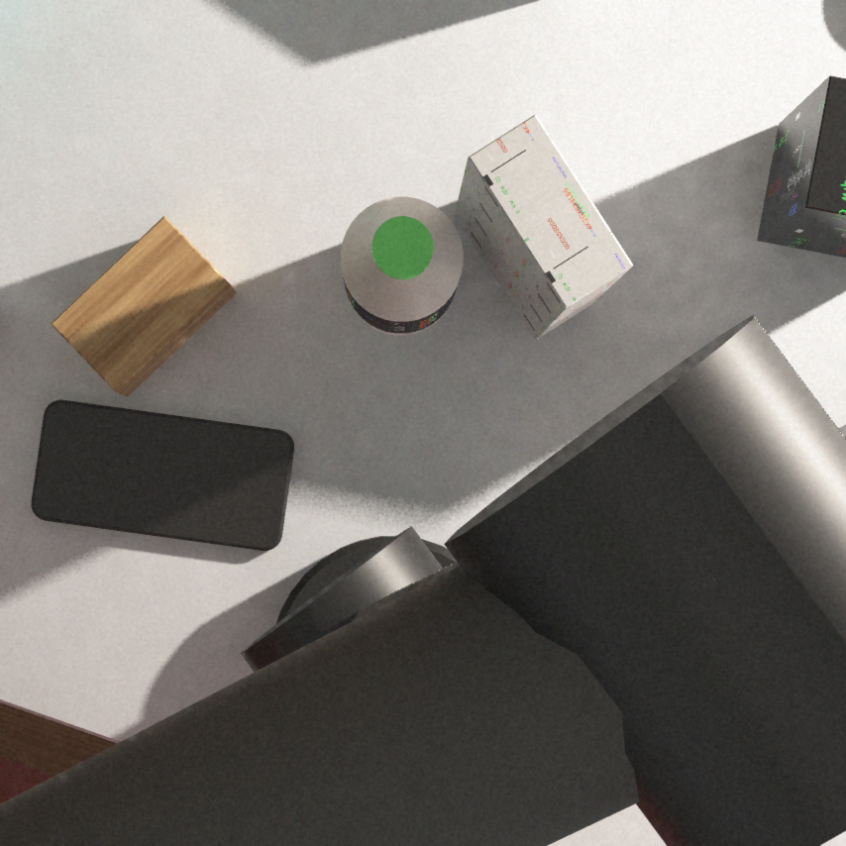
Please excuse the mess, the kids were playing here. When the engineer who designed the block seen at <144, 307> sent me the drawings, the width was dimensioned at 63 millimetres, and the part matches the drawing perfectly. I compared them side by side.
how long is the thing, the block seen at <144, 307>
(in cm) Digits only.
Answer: 9.3
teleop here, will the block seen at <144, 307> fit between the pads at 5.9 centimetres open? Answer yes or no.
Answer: No
